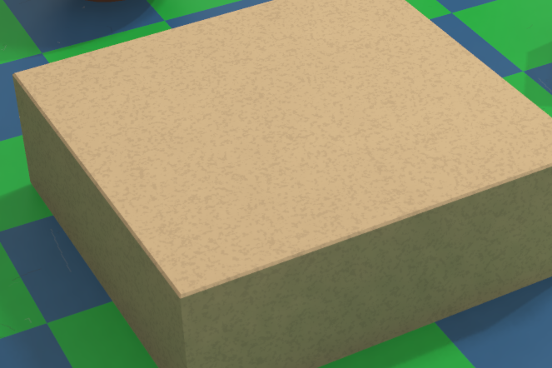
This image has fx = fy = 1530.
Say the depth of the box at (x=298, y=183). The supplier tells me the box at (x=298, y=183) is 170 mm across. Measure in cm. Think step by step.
Real size: about 17.0 cm (as stated)
Endpoints: (80, 253), (511, 85)
Size in the image = sqrt((511 - 80)^2 + (253 - 85)^2) = 463 px
Distance from the camera = focal length * real size / size in the image = 1530 * 17.0 / 463 = 56.2 cm
